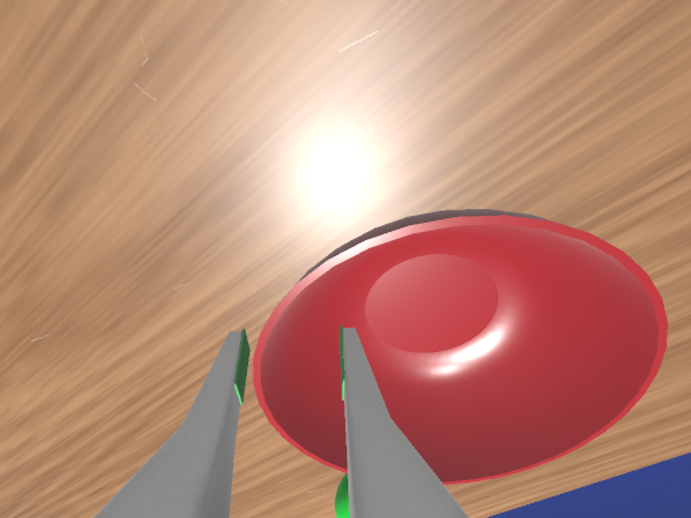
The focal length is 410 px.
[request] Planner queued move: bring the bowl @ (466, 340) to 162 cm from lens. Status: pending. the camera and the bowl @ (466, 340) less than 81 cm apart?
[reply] Yes.
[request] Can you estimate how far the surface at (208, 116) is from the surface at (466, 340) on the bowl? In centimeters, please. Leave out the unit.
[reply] 16
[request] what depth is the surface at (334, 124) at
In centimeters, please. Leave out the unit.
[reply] 15
